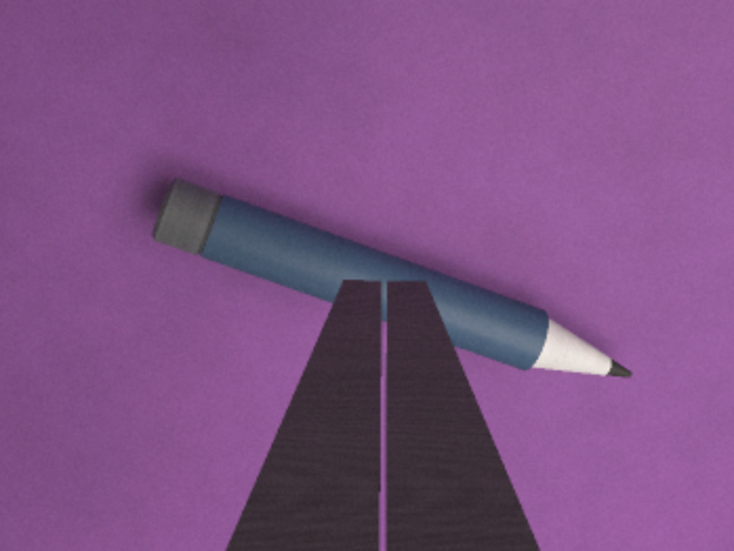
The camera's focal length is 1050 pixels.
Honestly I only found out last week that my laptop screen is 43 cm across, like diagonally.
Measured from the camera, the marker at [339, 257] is 22.5 cm away.
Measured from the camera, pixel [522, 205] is 23.1 cm away.
